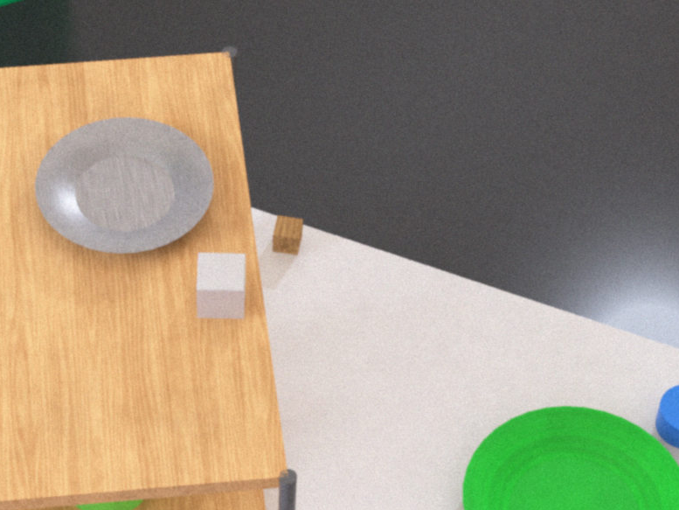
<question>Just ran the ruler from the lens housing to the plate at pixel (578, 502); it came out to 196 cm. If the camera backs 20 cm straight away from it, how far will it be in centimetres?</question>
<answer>216 cm</answer>
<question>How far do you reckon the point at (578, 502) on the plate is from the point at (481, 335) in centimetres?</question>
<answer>20 cm</answer>
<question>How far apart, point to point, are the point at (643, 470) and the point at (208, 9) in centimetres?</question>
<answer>161 cm</answer>
